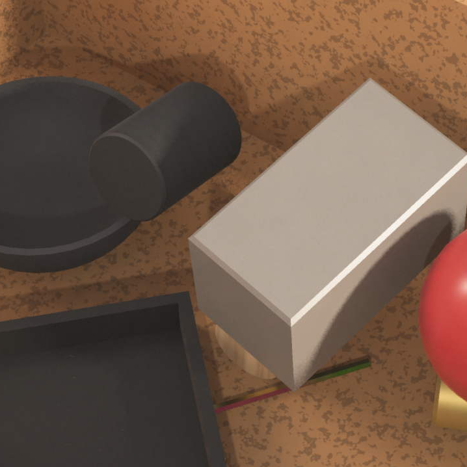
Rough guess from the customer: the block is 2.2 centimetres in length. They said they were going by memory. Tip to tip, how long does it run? 9.9 centimetres
